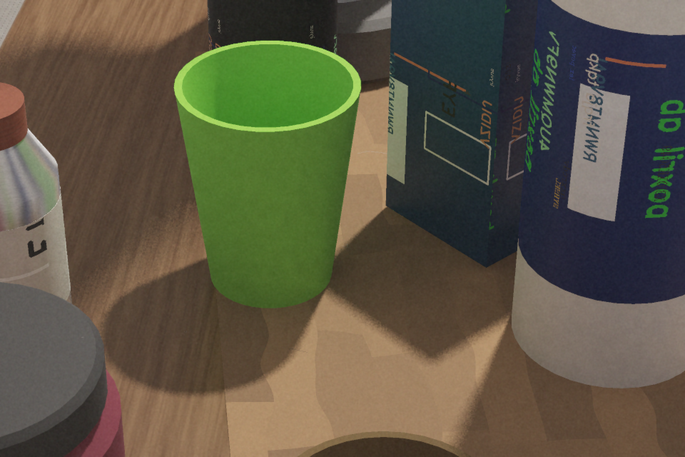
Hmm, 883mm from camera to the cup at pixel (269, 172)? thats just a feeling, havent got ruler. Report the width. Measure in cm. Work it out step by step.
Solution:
Distance ≈ 63.5 cm
Edges: (193, 188), (349, 158)
Span in pixels = sqrt((349 - 193)^2 + (188 - 158)^2) = 159 px
Focal length ≈ 1630 px
Physical span = distance * span in pixels / focal length = 63.5 * 159 / 1630 = 6.2 cm
